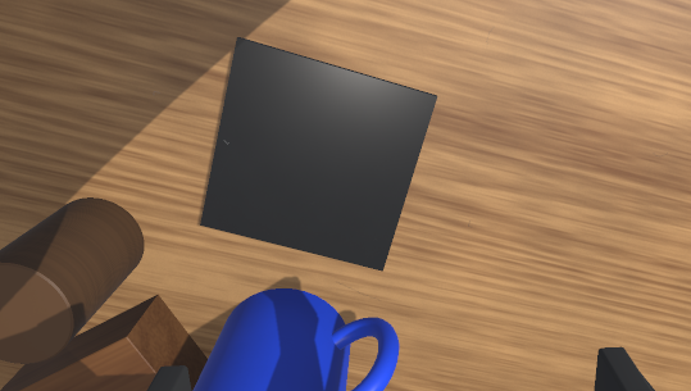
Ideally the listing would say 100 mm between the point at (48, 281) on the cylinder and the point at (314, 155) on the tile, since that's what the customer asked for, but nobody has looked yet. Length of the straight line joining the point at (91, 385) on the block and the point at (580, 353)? 267 mm
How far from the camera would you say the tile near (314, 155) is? 309 mm
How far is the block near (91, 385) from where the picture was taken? 317 mm
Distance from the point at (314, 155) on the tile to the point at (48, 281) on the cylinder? 129 mm
